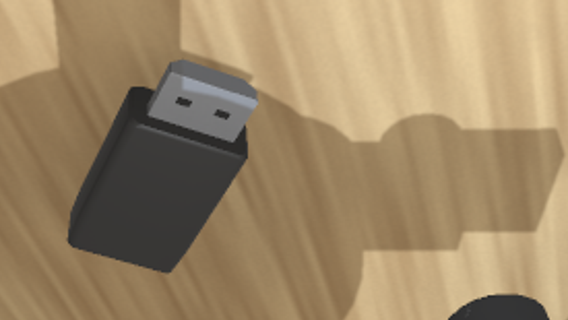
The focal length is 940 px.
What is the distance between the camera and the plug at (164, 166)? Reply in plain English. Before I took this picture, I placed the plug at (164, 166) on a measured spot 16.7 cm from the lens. According to the information above, 16.7 cm.
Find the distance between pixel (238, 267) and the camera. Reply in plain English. The camera is 20.5 cm from pixel (238, 267).
